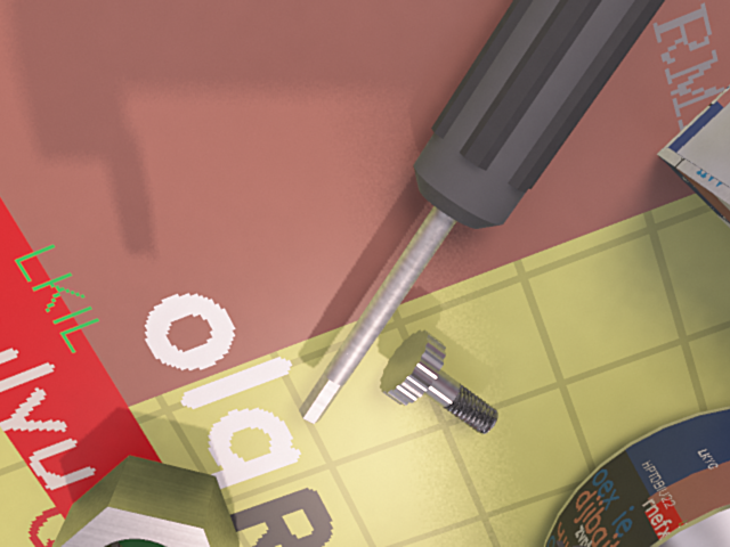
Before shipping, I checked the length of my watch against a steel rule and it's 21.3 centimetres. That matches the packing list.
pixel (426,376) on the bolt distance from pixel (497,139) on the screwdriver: 4.7 centimetres
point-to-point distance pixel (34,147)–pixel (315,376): 6.8 centimetres
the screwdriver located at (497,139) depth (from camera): 12.5 centimetres
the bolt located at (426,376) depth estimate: 14.8 centimetres
